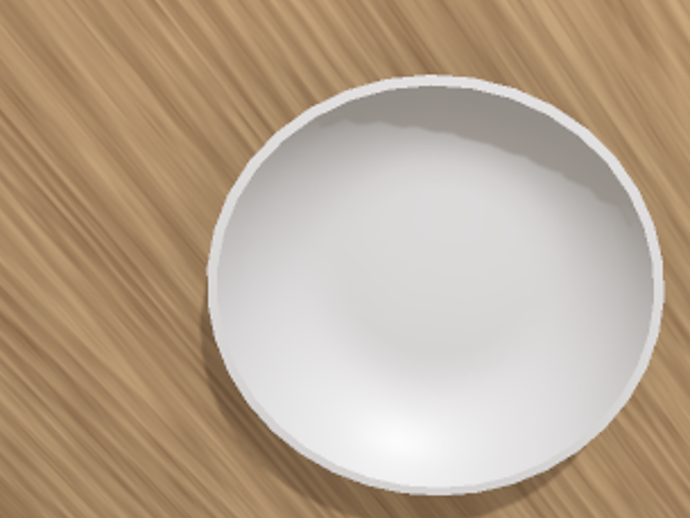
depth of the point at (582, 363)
317 millimeters
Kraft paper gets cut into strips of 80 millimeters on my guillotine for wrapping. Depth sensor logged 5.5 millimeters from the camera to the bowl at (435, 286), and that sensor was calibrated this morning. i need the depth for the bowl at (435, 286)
It looks closer to 322 millimeters, so I'd double-check that 5.5 millimeters.
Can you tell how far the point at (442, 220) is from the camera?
314 millimeters
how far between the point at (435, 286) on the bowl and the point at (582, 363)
53 millimeters
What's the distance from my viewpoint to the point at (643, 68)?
293 millimeters
